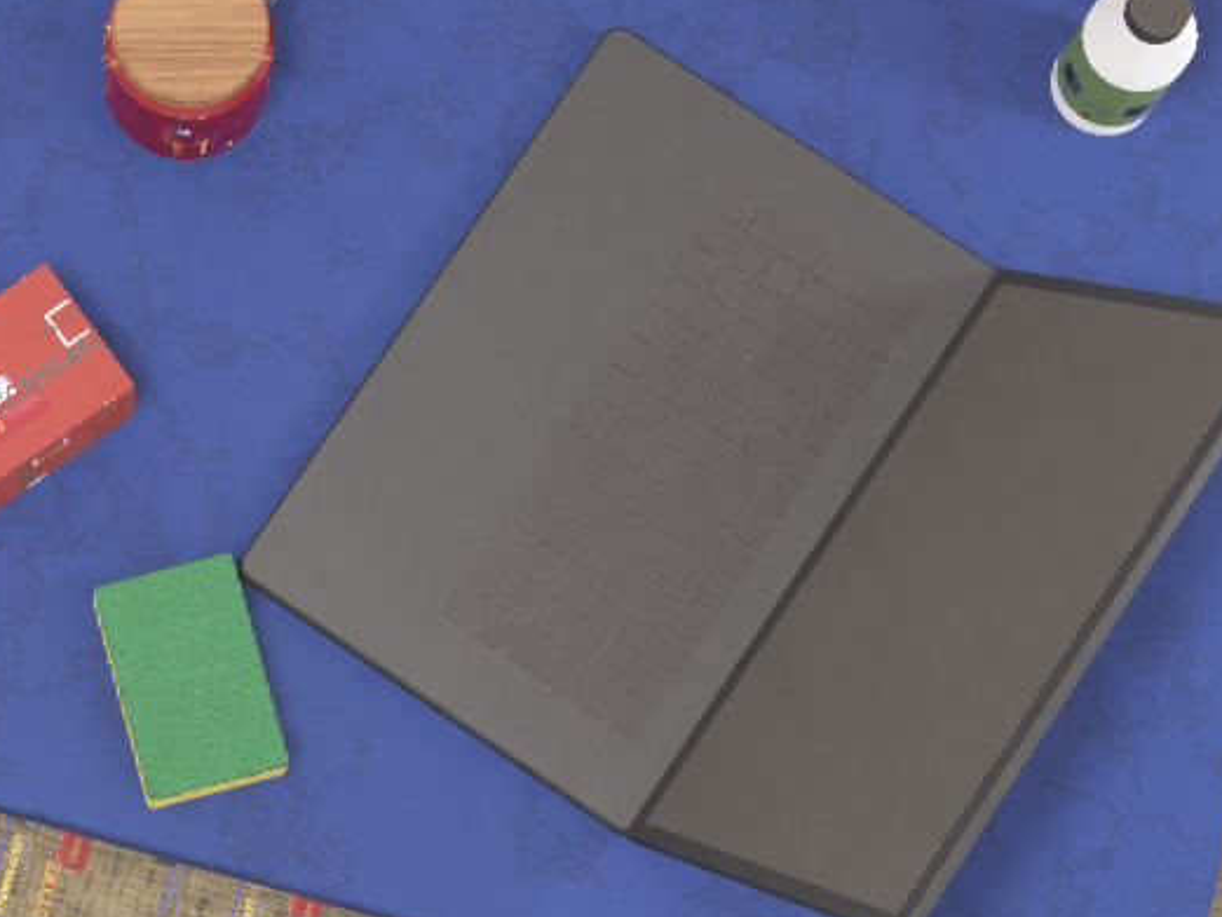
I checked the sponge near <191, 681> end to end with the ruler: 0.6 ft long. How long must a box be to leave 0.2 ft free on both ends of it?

1 ft

